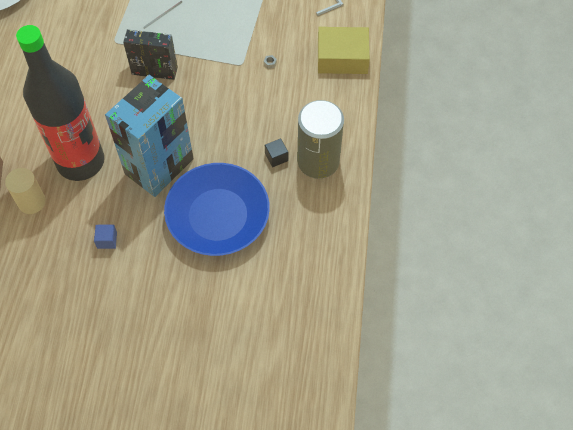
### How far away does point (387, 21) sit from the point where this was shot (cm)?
Roughly 250.1 centimetres

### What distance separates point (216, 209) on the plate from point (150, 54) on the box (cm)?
Roughly 27.6 centimetres

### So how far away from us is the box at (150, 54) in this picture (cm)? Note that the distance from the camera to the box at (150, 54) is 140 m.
About 135.2 centimetres, going by the photo. Is 140 m a typo?

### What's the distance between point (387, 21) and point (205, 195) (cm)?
Roughly 138.1 centimetres

